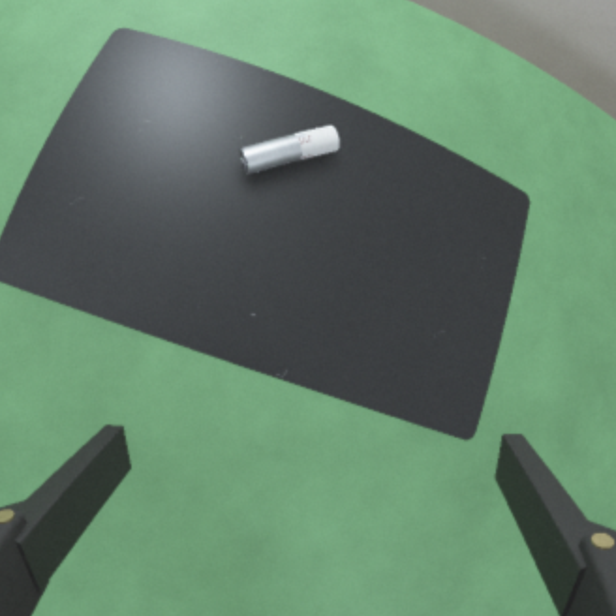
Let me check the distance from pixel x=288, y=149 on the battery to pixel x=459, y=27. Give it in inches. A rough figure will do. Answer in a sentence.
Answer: From pixel x=288, y=149 on the battery to pixel x=459, y=27 it is 9 inches.
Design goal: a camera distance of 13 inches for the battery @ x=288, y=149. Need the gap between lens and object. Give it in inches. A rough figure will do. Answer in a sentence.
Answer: The battery @ x=288, y=149 is at a depth of 12 inches.
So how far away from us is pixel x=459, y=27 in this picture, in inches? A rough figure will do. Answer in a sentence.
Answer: Pixel x=459, y=27 is at a depth of 15 inches.
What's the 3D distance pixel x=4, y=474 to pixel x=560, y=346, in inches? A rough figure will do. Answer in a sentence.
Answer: The distance from pixel x=4, y=474 to pixel x=560, y=346 is 17 inches.
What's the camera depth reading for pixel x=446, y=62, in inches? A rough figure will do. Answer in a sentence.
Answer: The depth of pixel x=446, y=62 is 14 inches.
